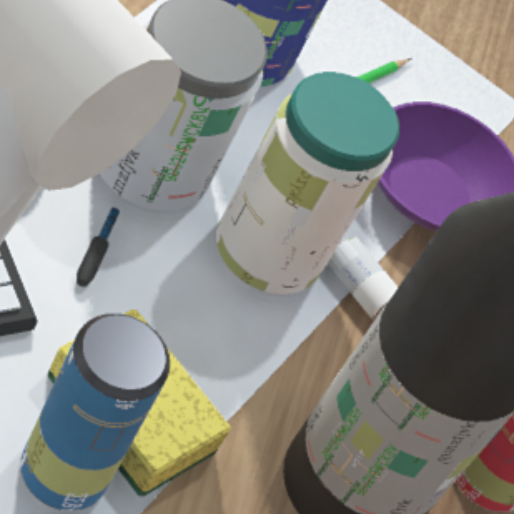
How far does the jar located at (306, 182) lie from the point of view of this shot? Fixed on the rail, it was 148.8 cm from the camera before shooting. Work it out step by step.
Depth = 148.8 cm (as stated)
Answer: 148.8 cm
